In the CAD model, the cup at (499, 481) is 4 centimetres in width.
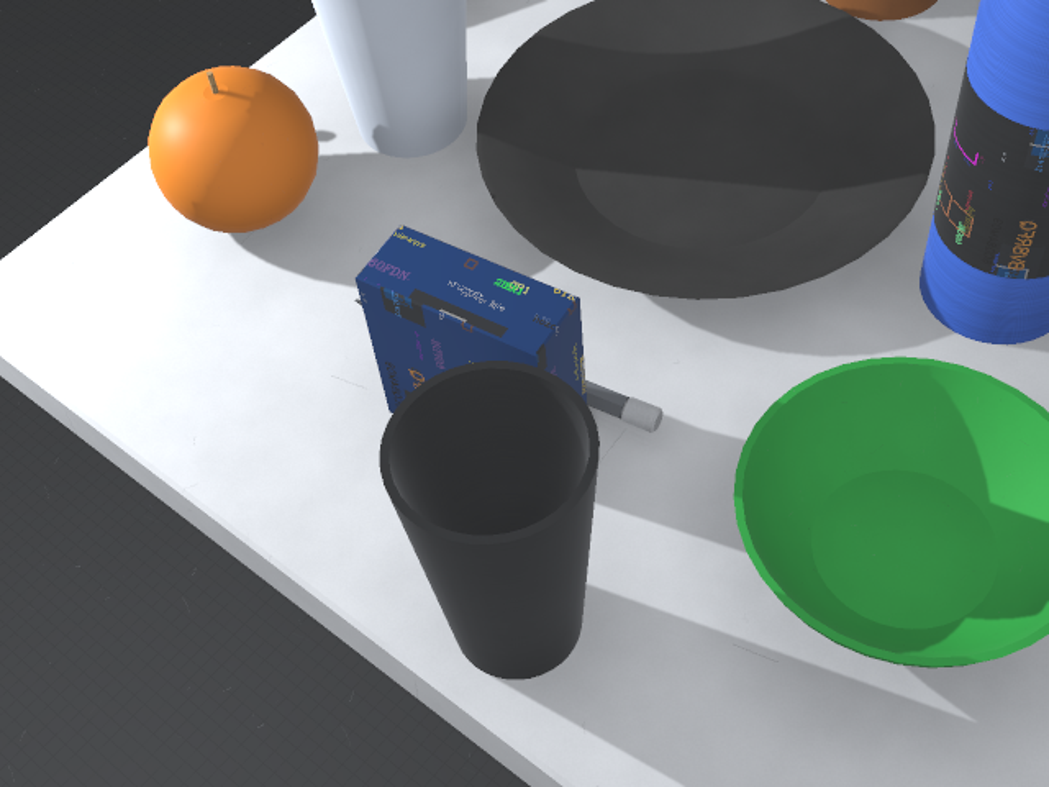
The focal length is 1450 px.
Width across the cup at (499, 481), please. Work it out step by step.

Real span ≈ 4.0 cm (your figure)
So the width is 4.0 cm.
